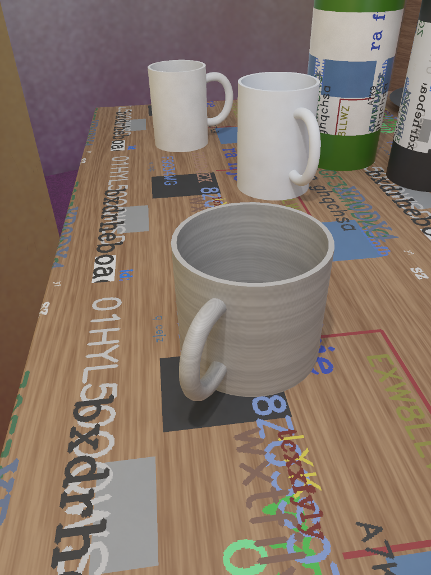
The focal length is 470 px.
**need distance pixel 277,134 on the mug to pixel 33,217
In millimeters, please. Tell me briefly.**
~454 mm

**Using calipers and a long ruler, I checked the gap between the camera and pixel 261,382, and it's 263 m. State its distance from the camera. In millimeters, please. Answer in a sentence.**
That 263 m doesn't fit this picture. I'd estimate 263 mm.

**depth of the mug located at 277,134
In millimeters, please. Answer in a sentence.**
It's roughly 432 mm from the lens.

